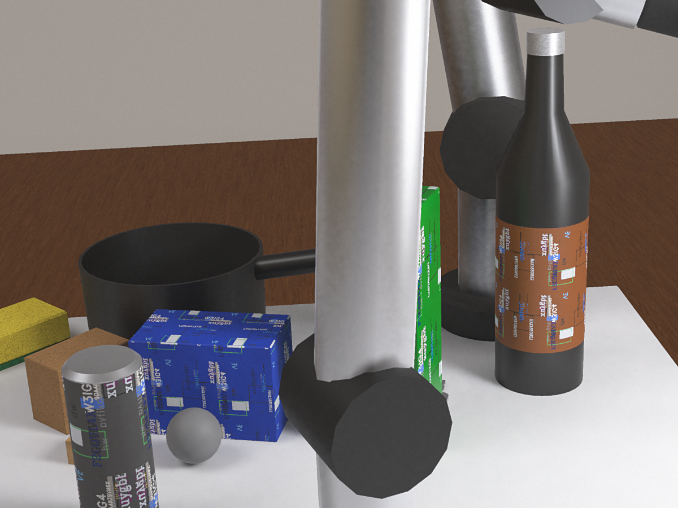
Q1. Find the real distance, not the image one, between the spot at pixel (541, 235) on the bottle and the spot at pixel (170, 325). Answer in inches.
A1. 12.1 inches.

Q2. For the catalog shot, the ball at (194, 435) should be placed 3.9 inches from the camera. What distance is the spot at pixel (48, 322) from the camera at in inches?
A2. 42.6 inches.

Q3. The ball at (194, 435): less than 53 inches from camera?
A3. Yes.

